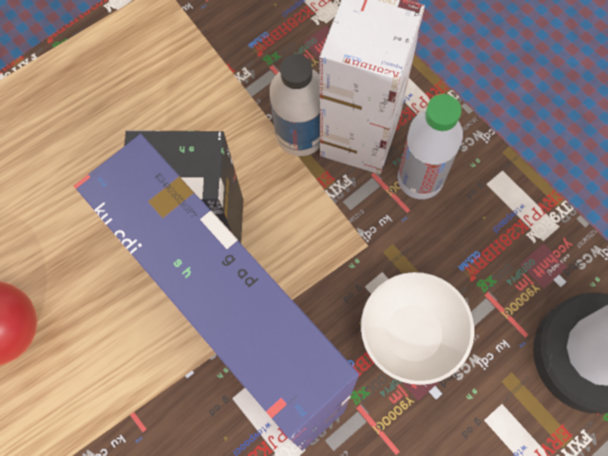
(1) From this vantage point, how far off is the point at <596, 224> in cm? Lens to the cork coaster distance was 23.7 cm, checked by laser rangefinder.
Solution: 141.2
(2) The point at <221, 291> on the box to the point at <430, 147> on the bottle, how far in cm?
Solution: 30.7
